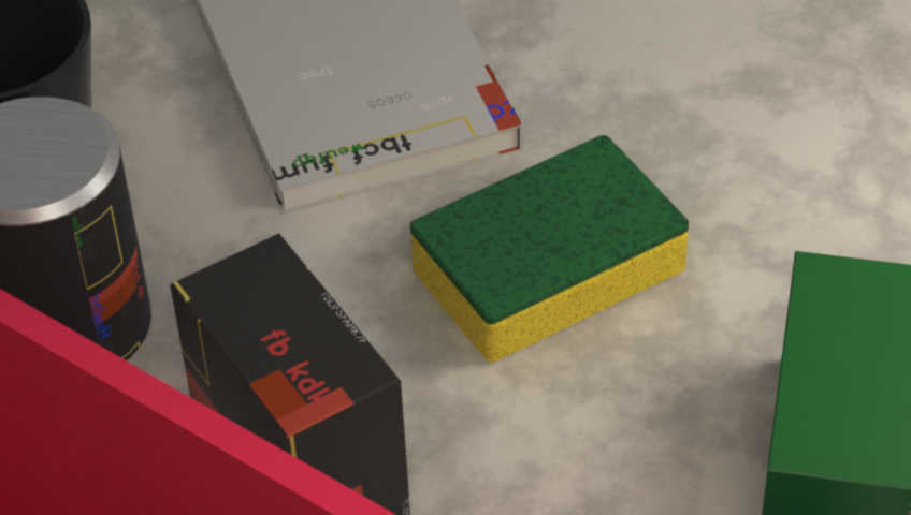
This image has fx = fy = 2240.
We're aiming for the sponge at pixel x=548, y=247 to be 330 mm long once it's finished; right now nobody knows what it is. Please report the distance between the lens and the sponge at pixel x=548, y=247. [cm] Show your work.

Physical size ≈ 11.0 cm
Edge pixels: (436, 299), (659, 191)
Apparent size = √((659 − 436)² + (299 − 191)²) = 248 px
Distance = focal length × physical size ÷ apparent size = 2240 × 11.0 ÷ 248 = 99.4 cm
